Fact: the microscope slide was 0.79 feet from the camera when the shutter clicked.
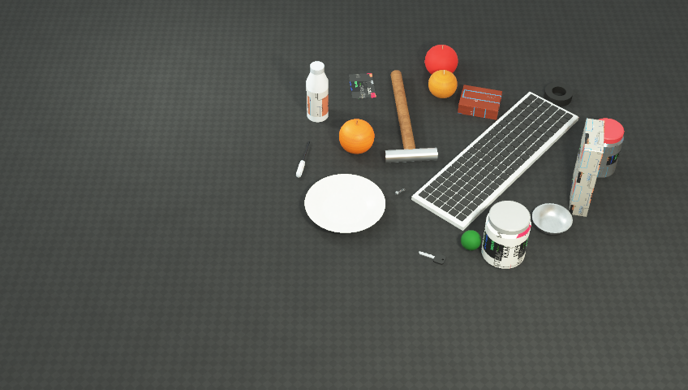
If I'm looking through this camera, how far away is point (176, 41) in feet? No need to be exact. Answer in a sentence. The distance from the camera to point (176, 41) is 8 feet.
